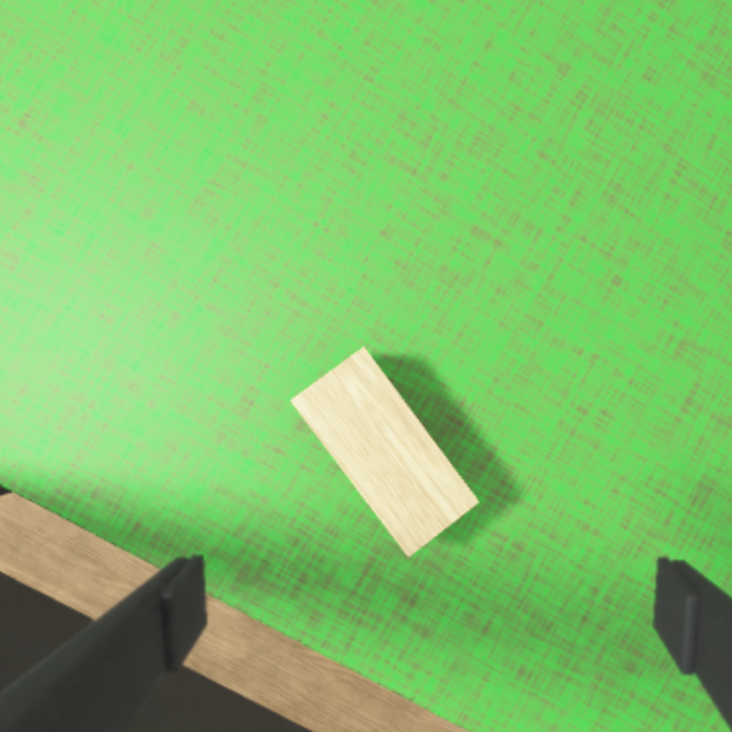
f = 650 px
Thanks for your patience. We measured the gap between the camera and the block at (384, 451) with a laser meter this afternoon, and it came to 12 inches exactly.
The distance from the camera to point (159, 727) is 26.4 inches.
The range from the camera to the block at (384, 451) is 12 inches.
